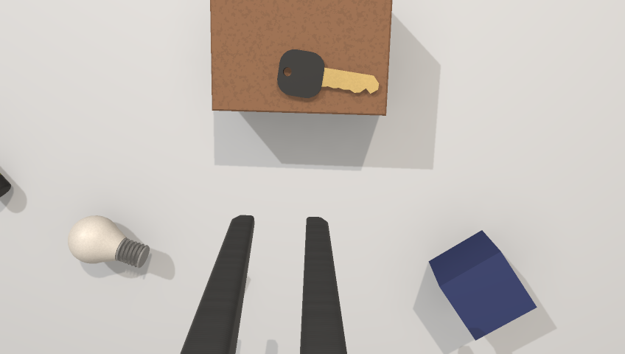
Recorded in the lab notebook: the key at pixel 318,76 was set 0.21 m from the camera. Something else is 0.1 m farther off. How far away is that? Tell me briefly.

That would be 0.31 m.

